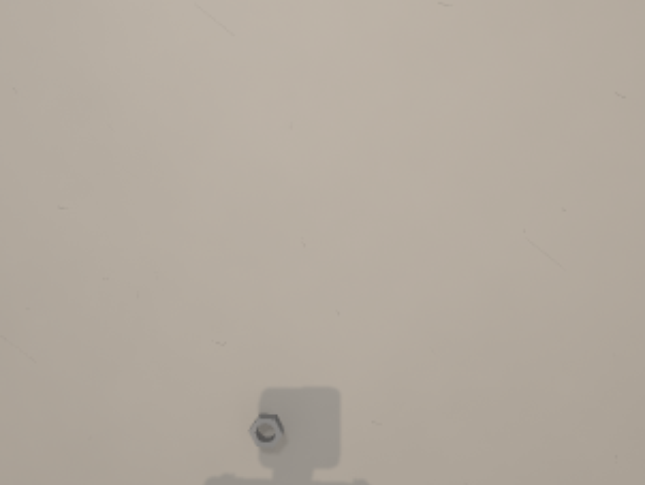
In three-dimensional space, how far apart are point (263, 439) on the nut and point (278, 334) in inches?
1.8
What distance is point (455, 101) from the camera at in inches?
8.9
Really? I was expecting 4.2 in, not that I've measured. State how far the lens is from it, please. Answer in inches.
8.9
